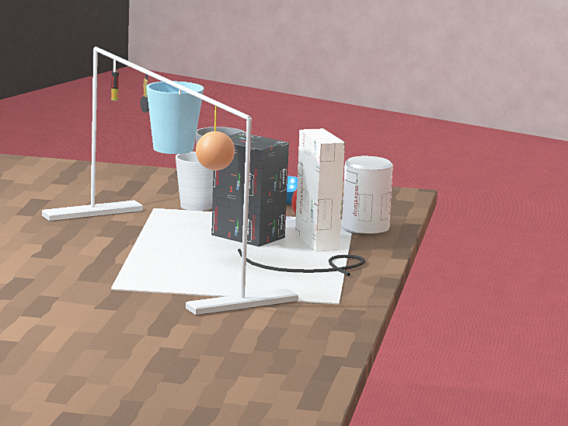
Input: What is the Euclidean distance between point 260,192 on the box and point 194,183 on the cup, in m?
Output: 0.22
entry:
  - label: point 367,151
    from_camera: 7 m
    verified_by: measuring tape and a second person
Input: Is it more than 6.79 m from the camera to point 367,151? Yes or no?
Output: Yes.
